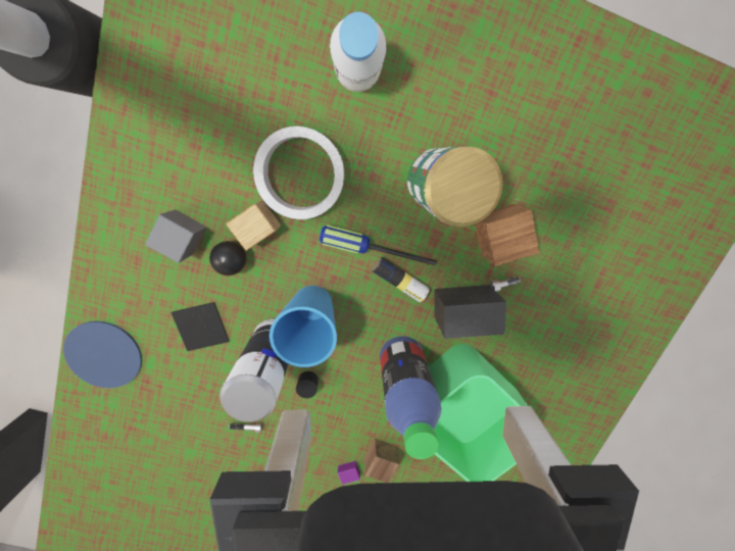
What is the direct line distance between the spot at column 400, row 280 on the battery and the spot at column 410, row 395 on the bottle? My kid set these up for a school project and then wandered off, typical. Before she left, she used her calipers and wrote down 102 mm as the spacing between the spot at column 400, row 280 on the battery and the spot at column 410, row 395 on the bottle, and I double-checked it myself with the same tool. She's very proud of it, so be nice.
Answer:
102 mm
